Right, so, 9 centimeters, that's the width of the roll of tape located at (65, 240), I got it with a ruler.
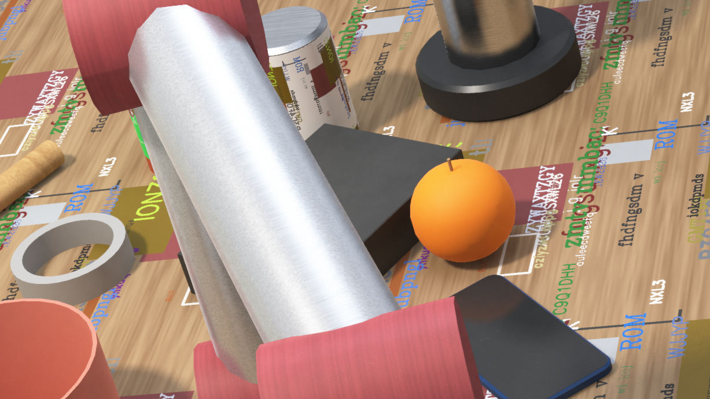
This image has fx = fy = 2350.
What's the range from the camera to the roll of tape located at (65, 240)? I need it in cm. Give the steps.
Actual size: about 9.0 cm (your figure)
Edges: (17, 282), (128, 238)
Size in pixels = sqrt((128 - 17)^2 + (282 - 238)^2) = 119 px
Depth = focal length * actual size / size in pixels = 2350 * 9.0 / 119 = 177.7 cm
